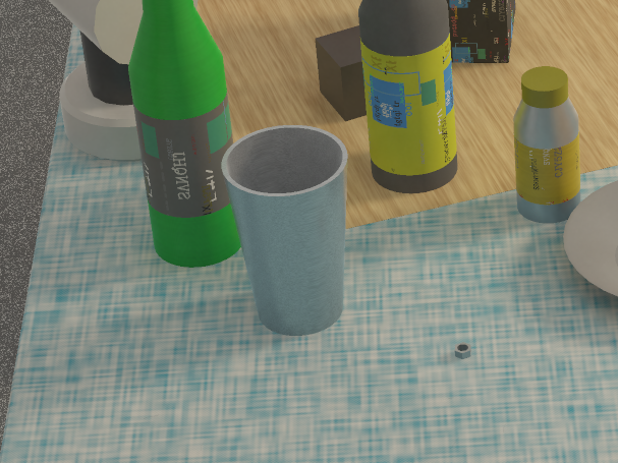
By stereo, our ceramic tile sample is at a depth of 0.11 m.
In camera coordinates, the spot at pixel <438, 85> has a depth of 1.65 m.
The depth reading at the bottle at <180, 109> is 1.57 m.
